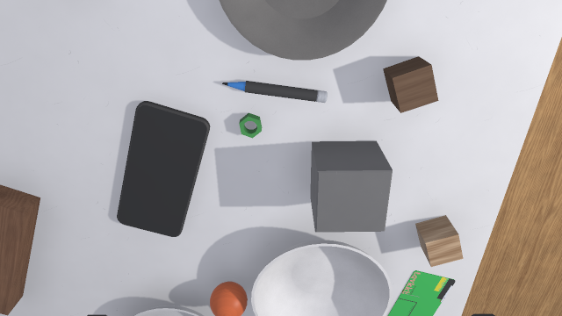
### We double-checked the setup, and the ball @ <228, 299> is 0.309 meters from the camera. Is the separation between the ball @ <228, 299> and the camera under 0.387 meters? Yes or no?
Yes.

